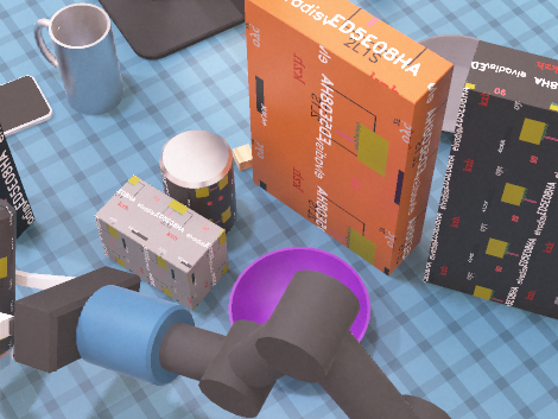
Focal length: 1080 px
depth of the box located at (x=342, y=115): 39.1 inches
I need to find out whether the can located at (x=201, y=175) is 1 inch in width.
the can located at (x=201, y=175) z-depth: 42.5 inches
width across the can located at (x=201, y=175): 2.8 inches
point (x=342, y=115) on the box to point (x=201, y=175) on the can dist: 6.7 inches
